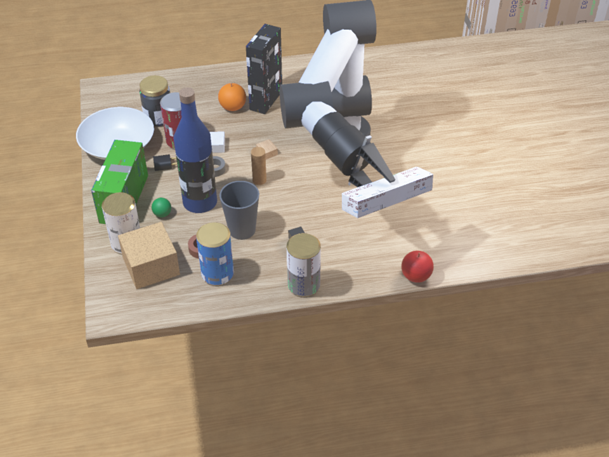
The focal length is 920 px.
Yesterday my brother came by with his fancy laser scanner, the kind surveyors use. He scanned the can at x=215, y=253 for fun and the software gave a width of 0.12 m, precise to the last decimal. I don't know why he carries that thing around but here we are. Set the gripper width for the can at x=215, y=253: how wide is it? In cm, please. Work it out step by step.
Actual span ≈ 12.0 cm (given)
Answer: 12.0 cm
